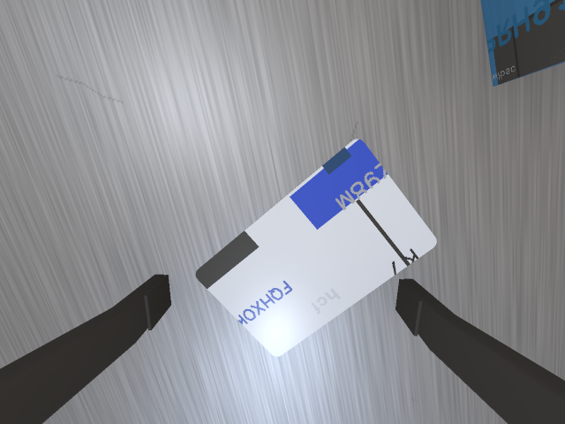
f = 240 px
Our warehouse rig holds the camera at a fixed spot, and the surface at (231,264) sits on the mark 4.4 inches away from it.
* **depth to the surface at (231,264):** 4.4 inches
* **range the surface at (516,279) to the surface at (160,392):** 7.4 inches
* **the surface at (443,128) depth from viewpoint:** 3.9 inches
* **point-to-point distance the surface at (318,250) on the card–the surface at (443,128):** 2.9 inches
